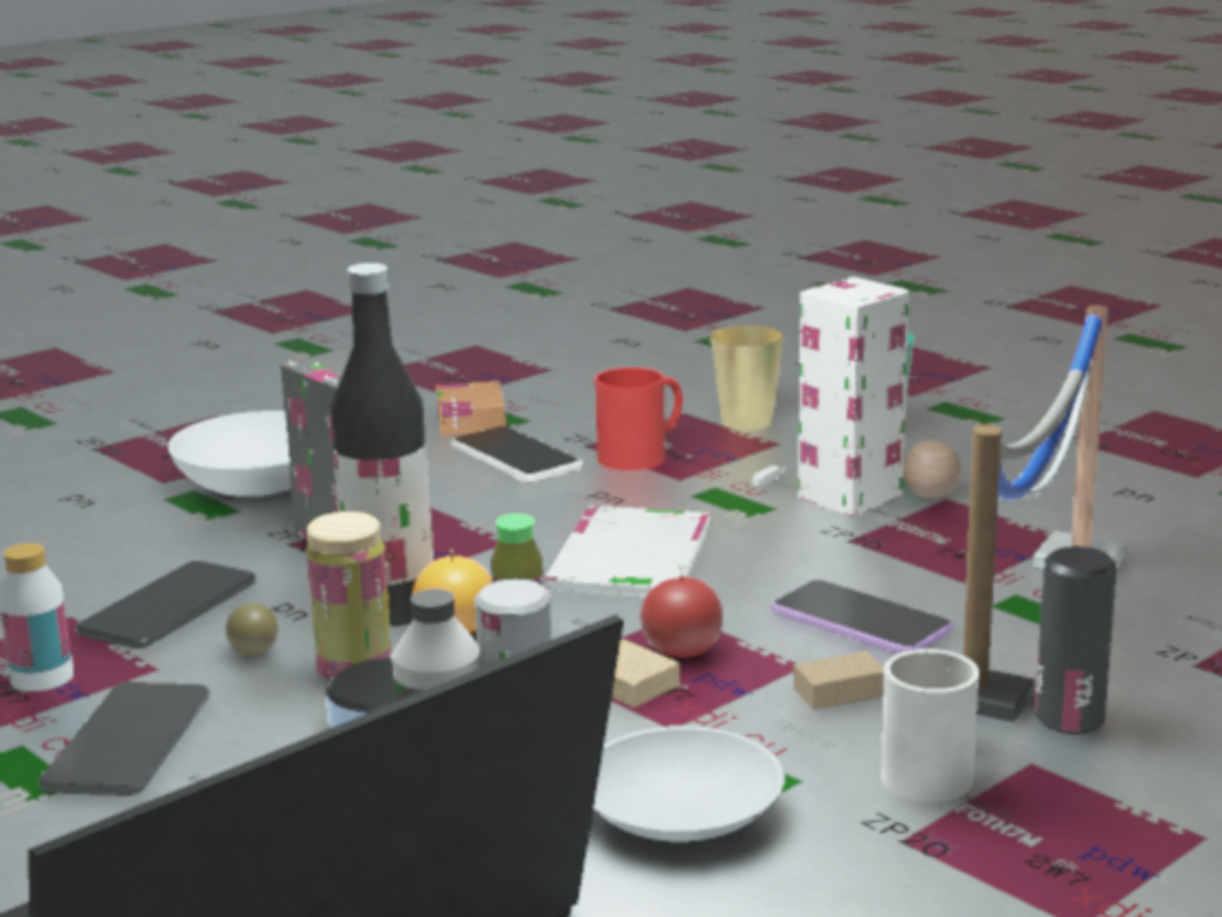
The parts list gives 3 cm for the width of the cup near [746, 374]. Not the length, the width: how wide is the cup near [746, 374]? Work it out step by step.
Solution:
Actual span ≈ 3.0 cm (given)
No estimate is needed, so the answer is 3.0 cm.
